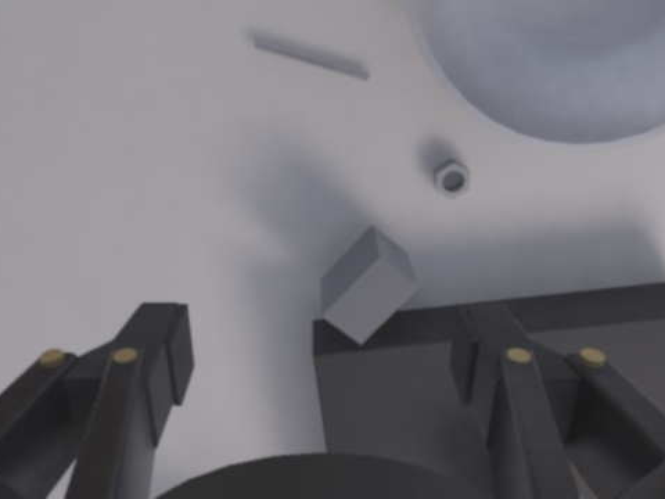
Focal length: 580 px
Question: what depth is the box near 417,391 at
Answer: 0.242 m

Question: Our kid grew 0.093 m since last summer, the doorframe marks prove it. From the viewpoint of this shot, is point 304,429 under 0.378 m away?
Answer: yes

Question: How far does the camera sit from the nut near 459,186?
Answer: 0.228 m

